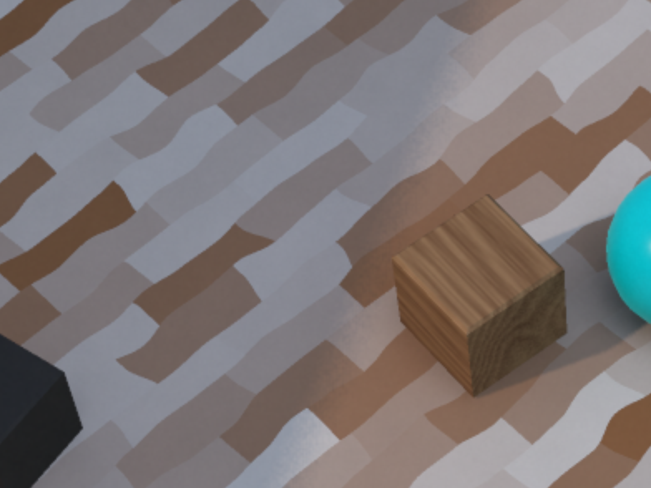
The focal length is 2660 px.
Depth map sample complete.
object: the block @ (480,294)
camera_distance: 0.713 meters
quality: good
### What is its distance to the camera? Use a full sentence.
The block @ (480,294) has a depth from the camera of 0.713 meters.

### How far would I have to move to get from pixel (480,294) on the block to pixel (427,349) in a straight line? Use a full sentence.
From pixel (480,294) on the block to pixel (427,349) it is 0.036 meters.

